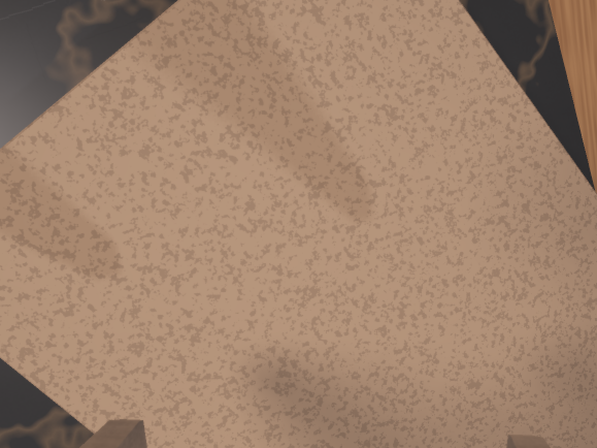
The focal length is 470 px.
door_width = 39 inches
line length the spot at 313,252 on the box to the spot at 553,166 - 3.6 inches
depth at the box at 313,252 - 6.1 inches
